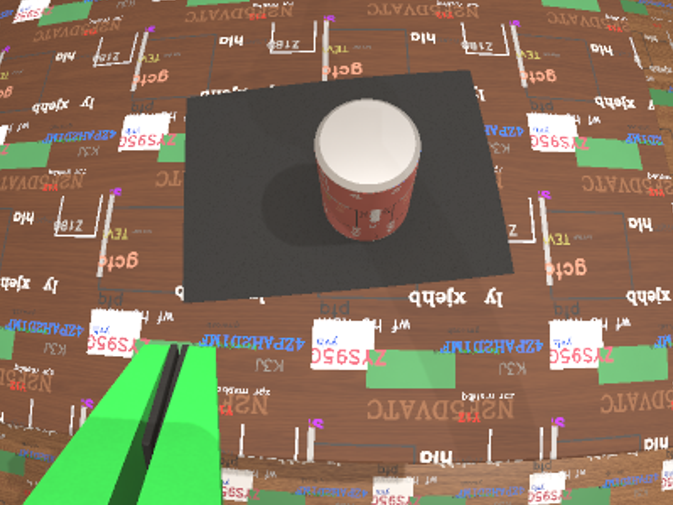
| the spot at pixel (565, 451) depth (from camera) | 41 cm |
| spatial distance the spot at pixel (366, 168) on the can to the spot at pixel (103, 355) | 28 cm |
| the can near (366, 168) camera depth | 36 cm |
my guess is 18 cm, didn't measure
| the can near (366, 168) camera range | 36 cm |
